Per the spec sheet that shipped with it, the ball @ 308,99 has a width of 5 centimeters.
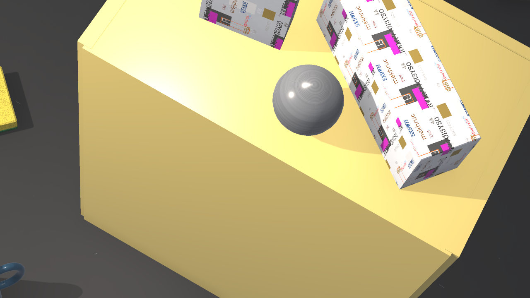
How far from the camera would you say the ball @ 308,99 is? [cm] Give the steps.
True size = 5.0 cm (from the question)
Edge pixels: (272, 100), (343, 100)
Size in pixels = 343 - 272 = 71 px
Focal length: about 1130 px
Depth = focal length * true size / size in pixels = 1130 * 5.0 / 71 = 79.6 cm
